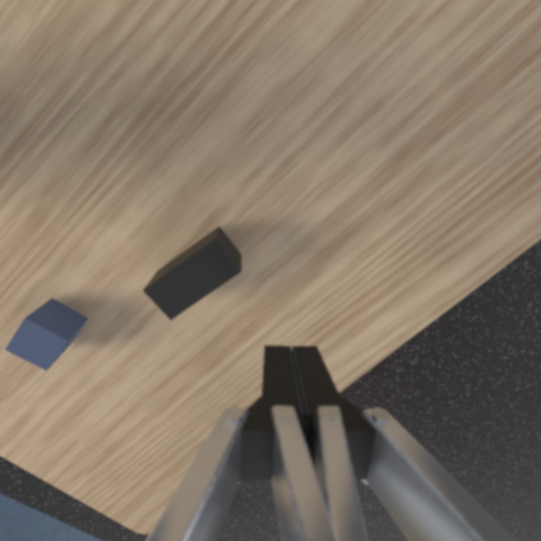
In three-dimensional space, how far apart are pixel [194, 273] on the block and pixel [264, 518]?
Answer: 0.289 metres
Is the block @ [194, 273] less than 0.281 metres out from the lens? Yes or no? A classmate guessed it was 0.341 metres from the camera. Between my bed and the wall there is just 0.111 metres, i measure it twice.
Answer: Yes
